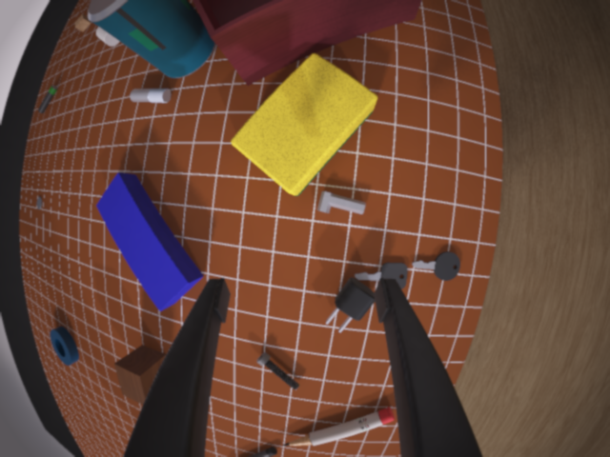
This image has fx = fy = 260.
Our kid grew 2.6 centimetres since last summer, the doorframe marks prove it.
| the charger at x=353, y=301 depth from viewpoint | 18.3 centimetres |
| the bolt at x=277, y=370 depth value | 21 centimetres |
